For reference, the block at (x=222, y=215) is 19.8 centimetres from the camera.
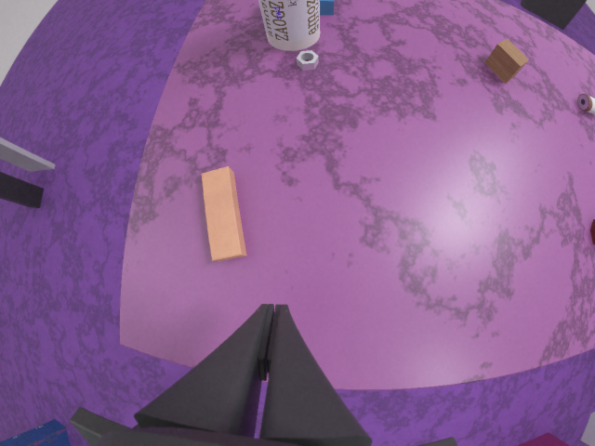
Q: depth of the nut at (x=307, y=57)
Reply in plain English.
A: Depth: 23.6 centimetres.
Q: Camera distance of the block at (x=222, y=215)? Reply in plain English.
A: It's 19.8 centimetres, as stated.
